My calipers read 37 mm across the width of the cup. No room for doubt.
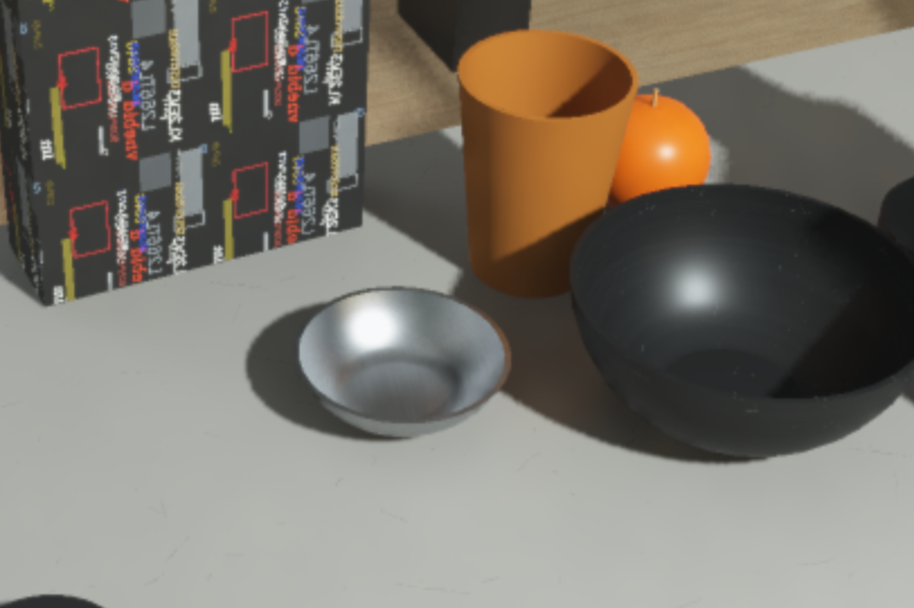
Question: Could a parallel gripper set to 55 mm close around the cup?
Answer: Yes.

